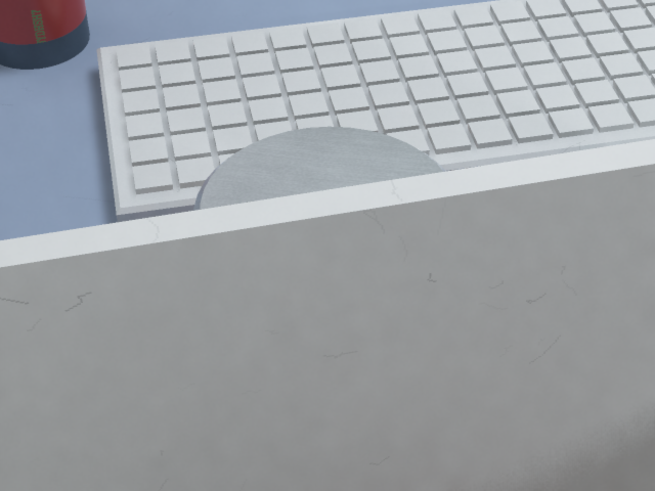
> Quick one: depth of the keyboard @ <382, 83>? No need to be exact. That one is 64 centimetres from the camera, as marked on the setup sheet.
64 centimetres
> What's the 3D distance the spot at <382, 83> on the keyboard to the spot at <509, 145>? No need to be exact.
7 centimetres
